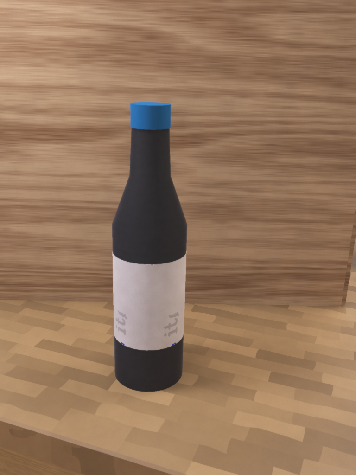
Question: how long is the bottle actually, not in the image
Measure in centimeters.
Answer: 23.3 cm

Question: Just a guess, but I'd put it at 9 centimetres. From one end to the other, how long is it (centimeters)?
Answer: 23.3 cm

